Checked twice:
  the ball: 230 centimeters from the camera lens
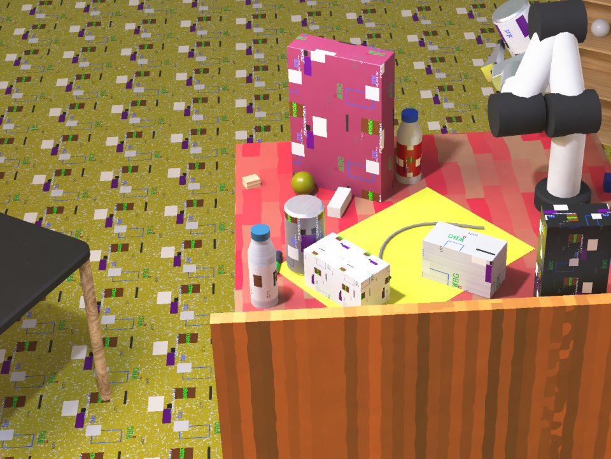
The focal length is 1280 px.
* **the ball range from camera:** 230 centimeters.
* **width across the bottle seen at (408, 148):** 4 centimeters.
